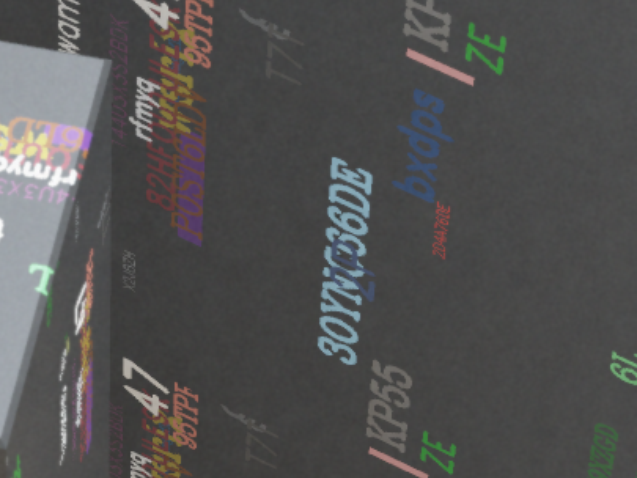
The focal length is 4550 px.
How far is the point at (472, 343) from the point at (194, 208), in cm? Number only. 4.9
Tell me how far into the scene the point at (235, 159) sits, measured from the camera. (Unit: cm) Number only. 68.7
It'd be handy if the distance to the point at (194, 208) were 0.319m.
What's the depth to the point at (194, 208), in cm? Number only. 70.3
